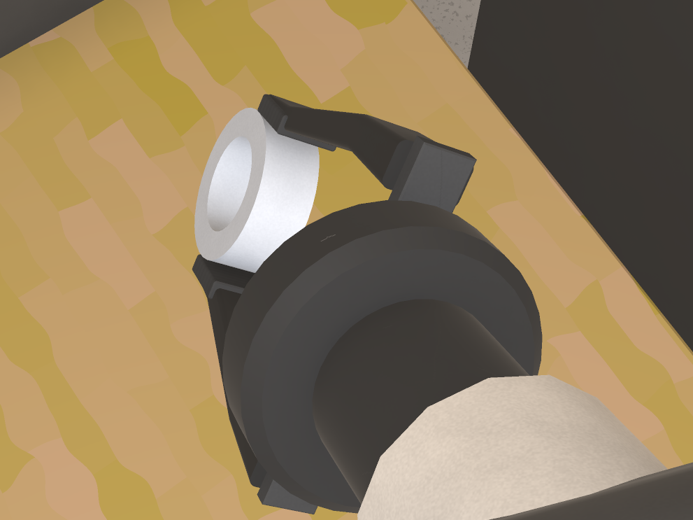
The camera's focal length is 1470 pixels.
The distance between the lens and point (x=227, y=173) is 493 millimeters.
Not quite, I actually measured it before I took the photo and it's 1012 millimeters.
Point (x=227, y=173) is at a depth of 1012 millimeters.
